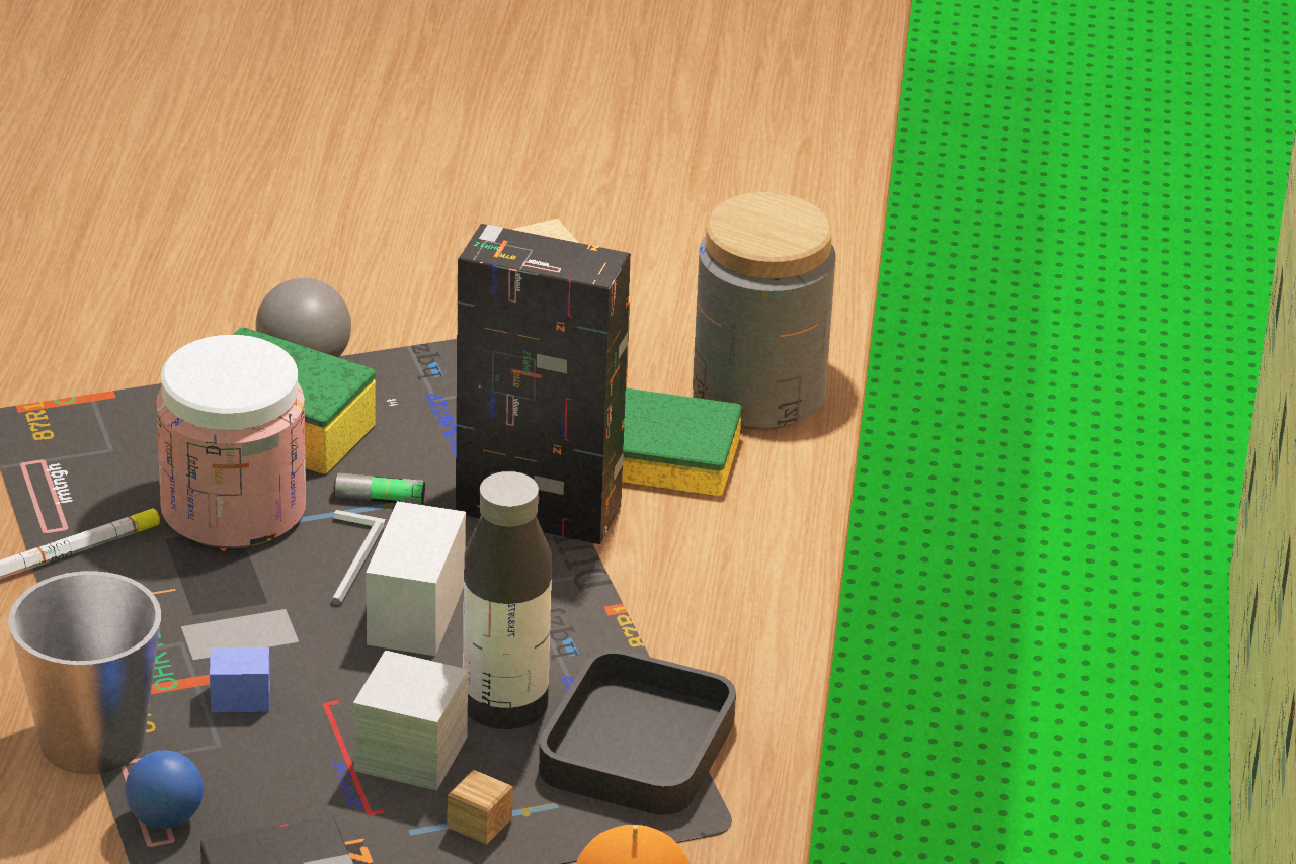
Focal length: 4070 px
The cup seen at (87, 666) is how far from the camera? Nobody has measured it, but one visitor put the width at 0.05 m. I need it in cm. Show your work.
Real size ≈ 6.9 cm
Edges: (25, 687), (155, 655)
Size in the image = sqrt((155 - 25)^2 + (687 - 655)^2) = 134 px
Distance from the camera = focal length * real size / size in the image = 4070 * 6.9 / 134 = 209.6 cm
